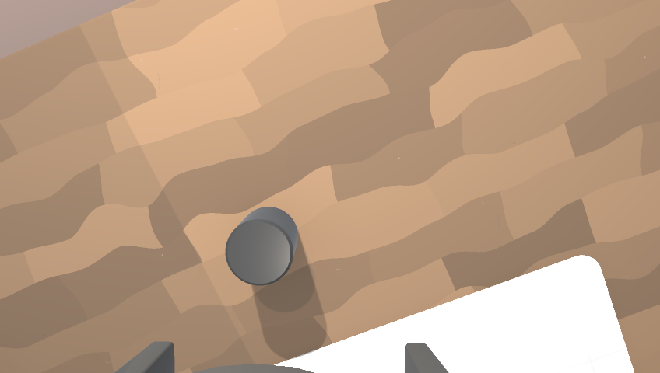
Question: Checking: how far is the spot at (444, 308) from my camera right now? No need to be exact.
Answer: Depth: 12 inches.

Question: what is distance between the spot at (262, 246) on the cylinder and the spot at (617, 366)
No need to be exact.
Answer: ~9 inches

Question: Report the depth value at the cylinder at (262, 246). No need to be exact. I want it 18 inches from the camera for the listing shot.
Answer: 10 inches.

